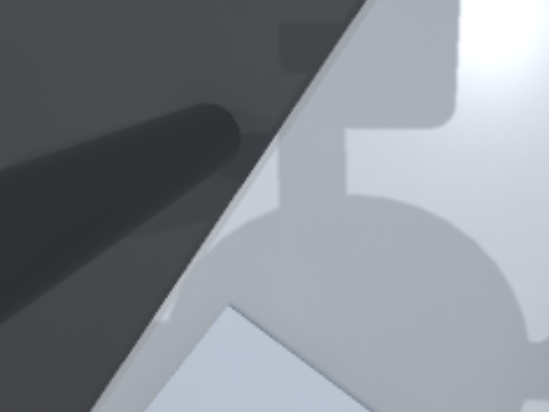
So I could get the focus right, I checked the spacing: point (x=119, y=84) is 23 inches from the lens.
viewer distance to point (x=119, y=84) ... 23 inches
